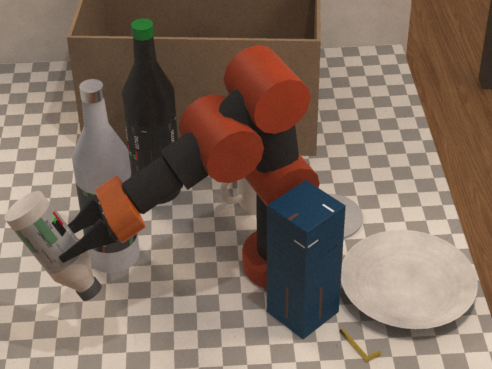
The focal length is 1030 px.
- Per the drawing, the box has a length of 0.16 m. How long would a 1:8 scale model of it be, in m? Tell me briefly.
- That comes to 0.02 m.
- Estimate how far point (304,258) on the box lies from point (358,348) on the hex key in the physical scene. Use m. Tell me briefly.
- Straight line: 0.12 m.
